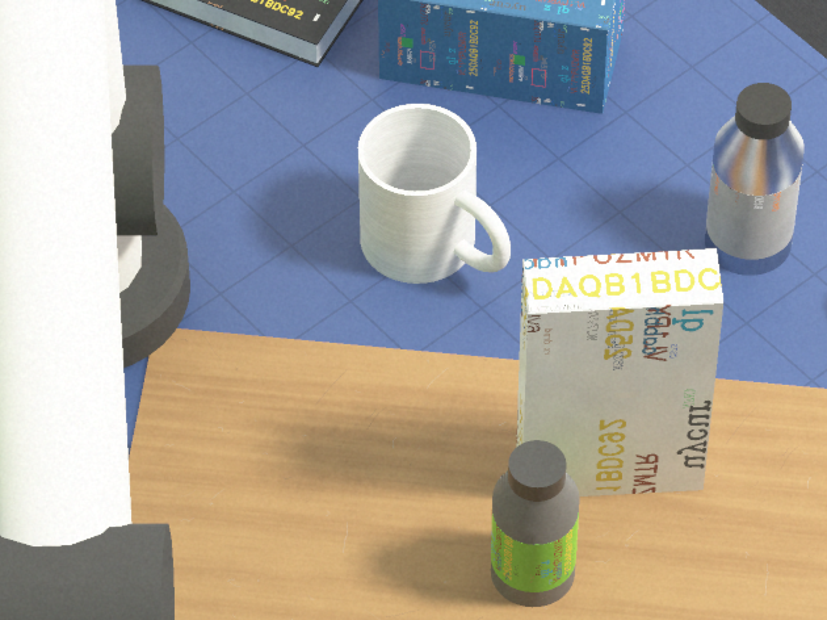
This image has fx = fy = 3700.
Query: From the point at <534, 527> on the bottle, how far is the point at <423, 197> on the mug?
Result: approx. 0.23 meters
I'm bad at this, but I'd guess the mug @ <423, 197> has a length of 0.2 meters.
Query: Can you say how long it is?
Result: approx. 0.1 meters
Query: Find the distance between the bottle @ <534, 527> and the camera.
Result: approx. 1.94 meters
